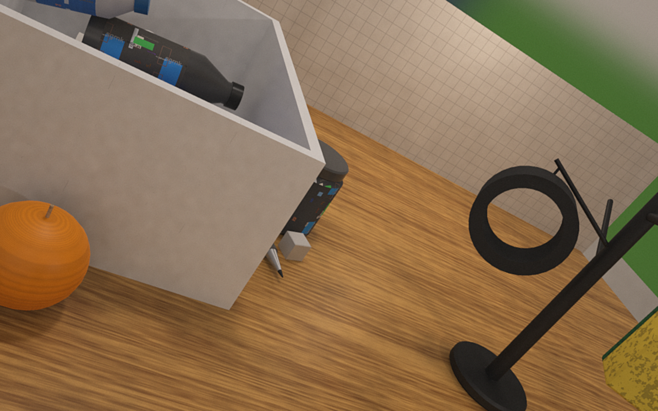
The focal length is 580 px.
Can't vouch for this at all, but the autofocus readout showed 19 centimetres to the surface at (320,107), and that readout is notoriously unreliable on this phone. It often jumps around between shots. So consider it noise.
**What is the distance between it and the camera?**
Approx. 116.6 centimetres

